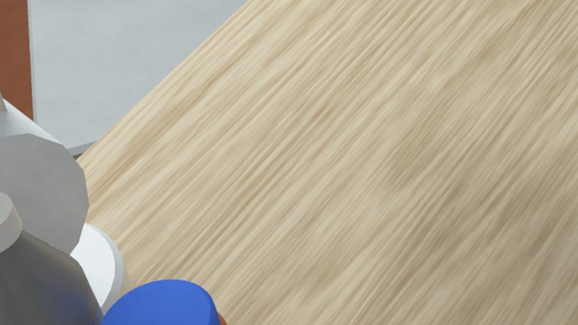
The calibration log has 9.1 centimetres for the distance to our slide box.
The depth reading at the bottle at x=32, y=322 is 51.8 centimetres.
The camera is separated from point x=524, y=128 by 75.6 centimetres.
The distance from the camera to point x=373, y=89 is 82.1 centimetres.
